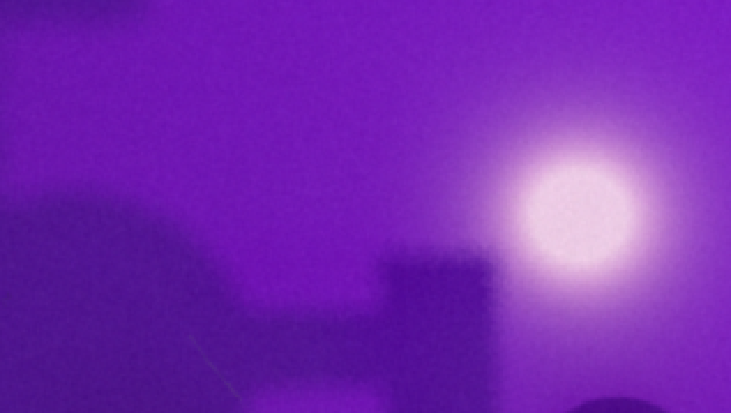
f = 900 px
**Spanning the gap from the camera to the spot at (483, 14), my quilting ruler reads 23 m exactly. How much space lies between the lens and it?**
23 m can't be right. It looks like about 23.1 centimeters.

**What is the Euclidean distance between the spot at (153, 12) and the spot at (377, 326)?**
Around 10 centimeters.

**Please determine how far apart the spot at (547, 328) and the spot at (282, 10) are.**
Estimated: 10.8 centimeters.

